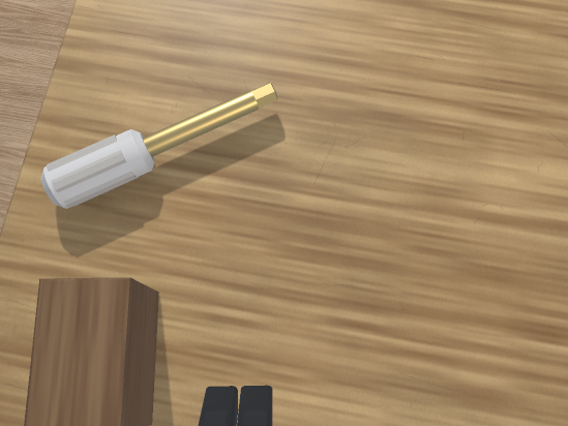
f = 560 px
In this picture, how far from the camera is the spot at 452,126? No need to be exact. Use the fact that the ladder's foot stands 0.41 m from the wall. About 0.26 m
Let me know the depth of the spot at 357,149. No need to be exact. About 0.26 m
